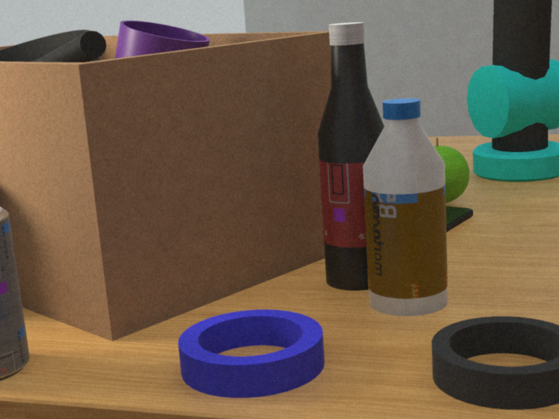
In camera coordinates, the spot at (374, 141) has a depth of 30.3 inches.
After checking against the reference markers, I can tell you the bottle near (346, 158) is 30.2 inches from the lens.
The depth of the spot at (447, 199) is 41.6 inches.
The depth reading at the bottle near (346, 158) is 30.2 inches.
